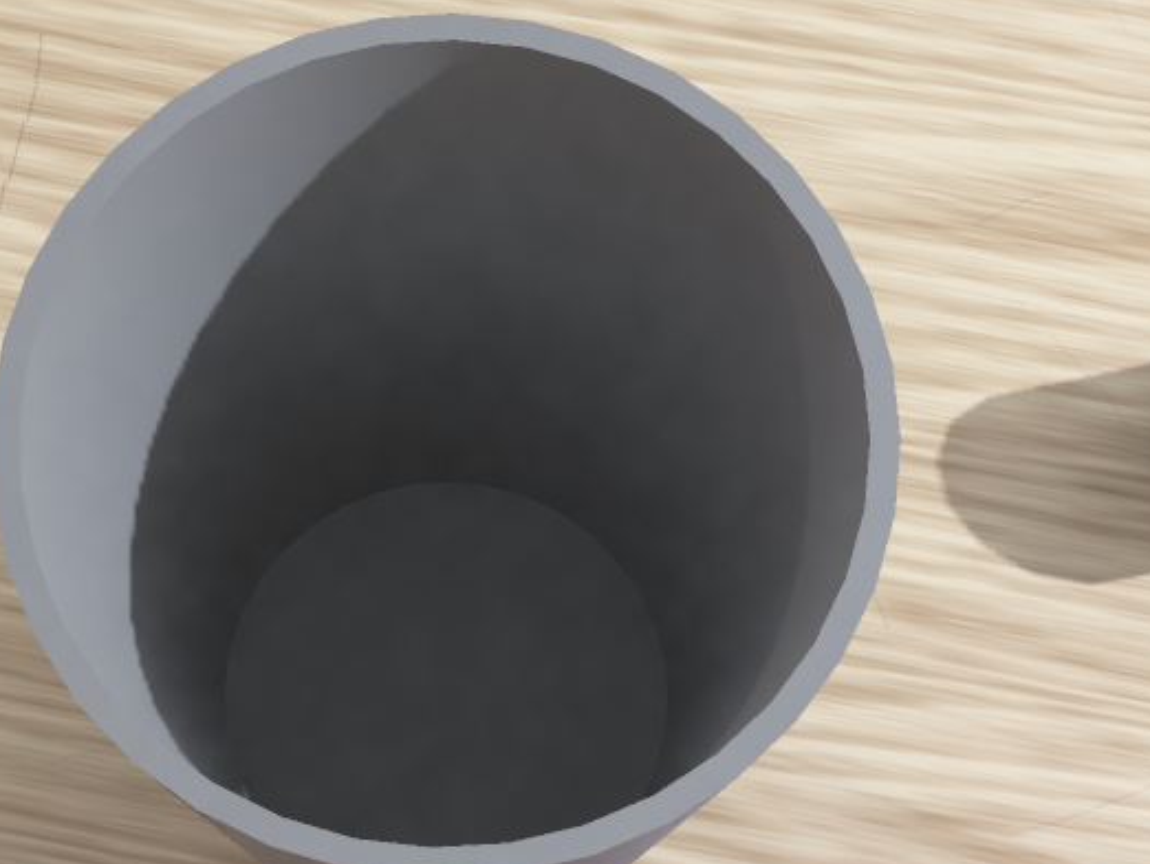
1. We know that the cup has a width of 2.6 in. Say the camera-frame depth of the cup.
12.8 in.
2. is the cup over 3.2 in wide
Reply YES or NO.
NO.
